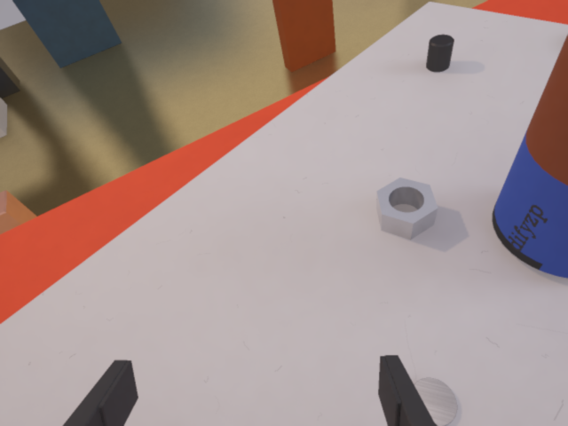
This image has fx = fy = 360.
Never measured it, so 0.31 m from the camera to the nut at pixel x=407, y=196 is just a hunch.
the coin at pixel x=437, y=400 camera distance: 0.162 m.
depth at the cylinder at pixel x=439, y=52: 0.303 m.
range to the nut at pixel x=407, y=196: 0.229 m.
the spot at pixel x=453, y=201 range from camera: 0.23 m.
